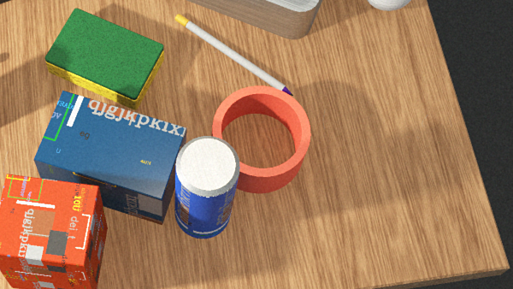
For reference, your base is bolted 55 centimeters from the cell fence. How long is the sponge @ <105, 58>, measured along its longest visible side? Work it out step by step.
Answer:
Depth ≈ 90.0 cm
Endpoints: (57, 37), (153, 79)
Size in pixels = √((153 − 57)² + (79 − 37)²) = 105 px
Focal length ≈ 900 px
True size = depth × size in pixels / focal length = 90.0 × 105 / 900 = 10.5 cm
